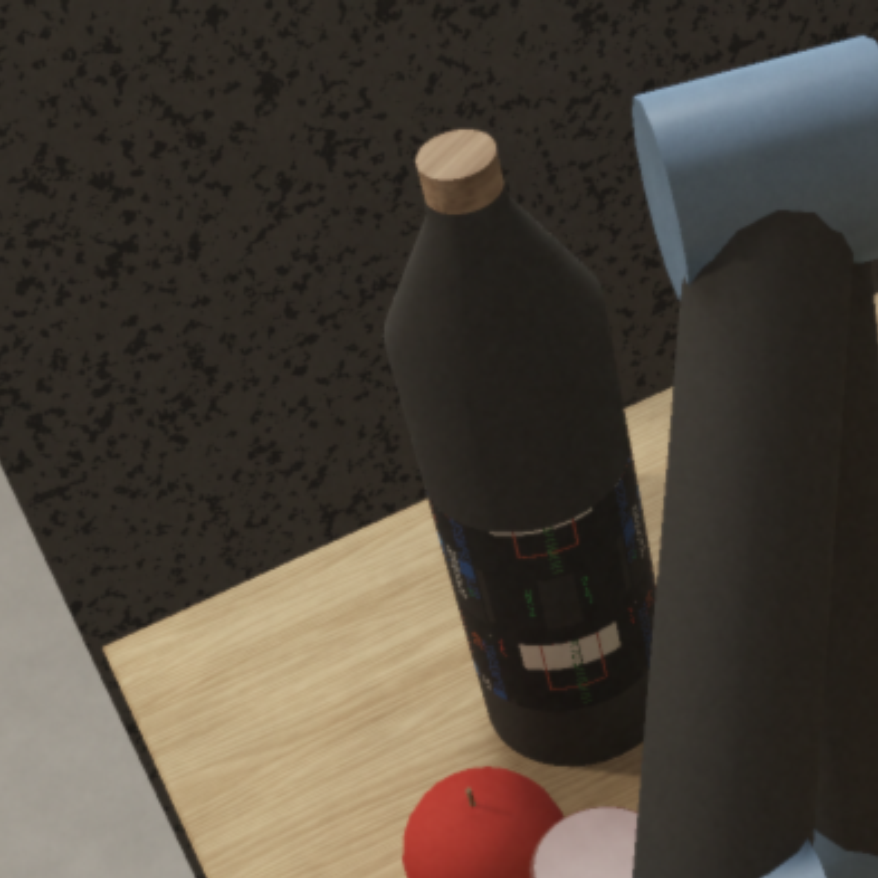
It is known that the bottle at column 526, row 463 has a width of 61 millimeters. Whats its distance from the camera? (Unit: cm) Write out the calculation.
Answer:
Actual size ≈ 6.1 cm (from the question)
Edge pixels: (421, 473), (623, 422)
Apparent size = sqrt((623 - 421)^2 + (473 - 422)^2) = 208 px
Focal length ≈ 2160 px
Depth = focal length * actual size / apparent size = 2160 * 6.1 / 208 = 63.3 cm
